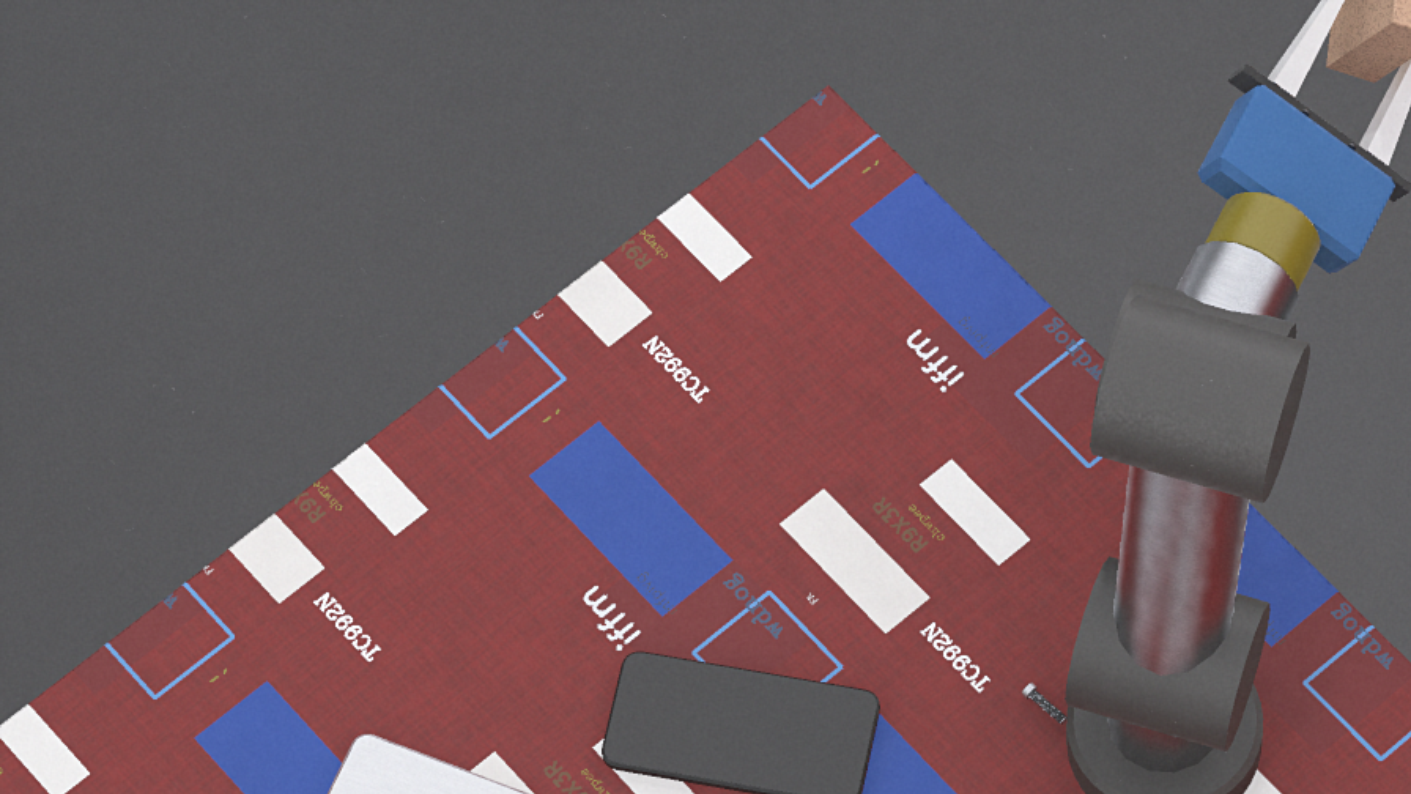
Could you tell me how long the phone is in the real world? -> approx. 0.15 m
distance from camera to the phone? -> approx. 3.07 m
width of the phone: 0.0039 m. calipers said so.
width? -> That 0.0039 m doesn't fit this picture. I'd estimate 0.07 m.
